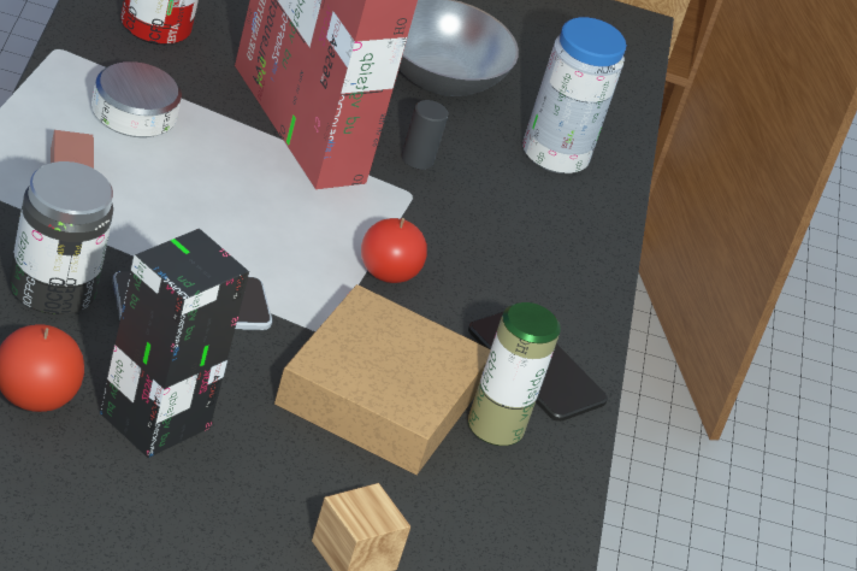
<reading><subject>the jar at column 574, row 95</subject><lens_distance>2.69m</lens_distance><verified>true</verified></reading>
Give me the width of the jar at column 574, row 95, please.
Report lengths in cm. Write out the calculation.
Distance from the camera = 269.0 cm (given)
Edge pixels: (542, 84), (608, 106)
Span in pixels = √((608 - 542)² + (106 - 84)²) = 70 px
Focal length ≈ 2650 px
True span = distance from the camera · span in pixels / focal length = 269.0 · 70 / 2650 = 7.1 cm
